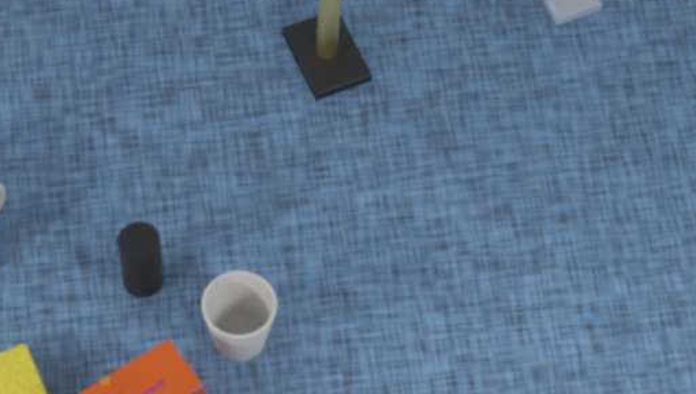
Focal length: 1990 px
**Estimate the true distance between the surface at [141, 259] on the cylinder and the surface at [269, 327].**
Approximately 0.14 metres

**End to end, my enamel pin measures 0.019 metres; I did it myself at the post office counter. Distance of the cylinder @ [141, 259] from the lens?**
Approximately 1.94 metres

